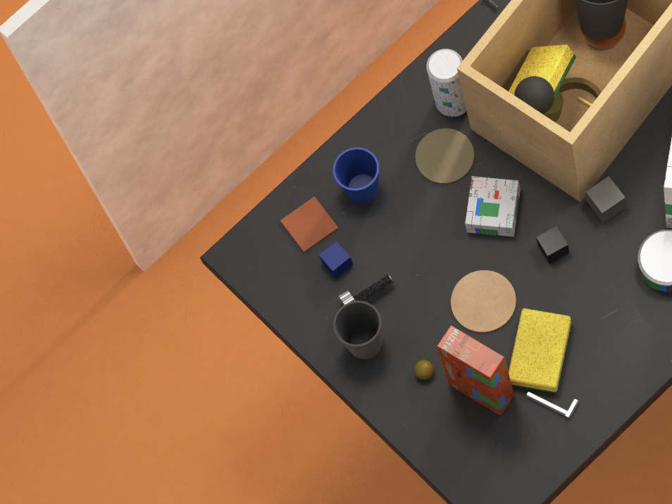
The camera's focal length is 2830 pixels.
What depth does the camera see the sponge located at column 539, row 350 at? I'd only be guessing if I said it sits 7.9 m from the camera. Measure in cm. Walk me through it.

True size ≈ 7.2 cm
Edges: (514, 345), (564, 355)
Size in pixels = sqrt((564 - 514)^2 + (355 - 345)^2) = 51 px
Depth = focal length * true size / size in pixels = 2830 * 7.2 / 51 = 399.5 cm
